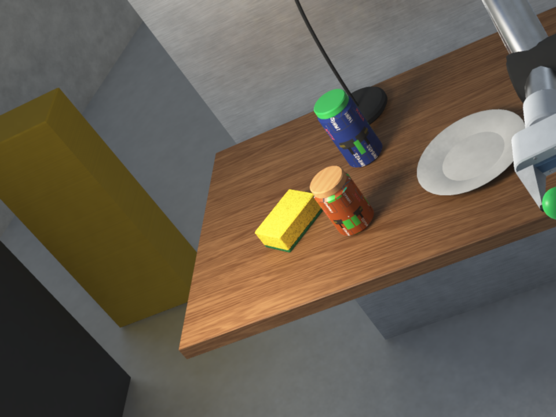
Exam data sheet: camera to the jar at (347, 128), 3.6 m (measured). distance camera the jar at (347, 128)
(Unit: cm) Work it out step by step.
Depth = 360.0 cm (from the question)
Answer: 360.0 cm
